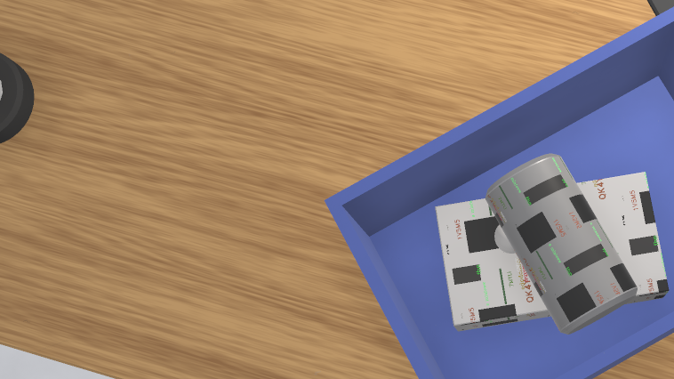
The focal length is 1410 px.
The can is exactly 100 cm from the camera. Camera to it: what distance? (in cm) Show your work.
Depth ≈ 100.0 cm (as stated)
Answer: 100.0 cm
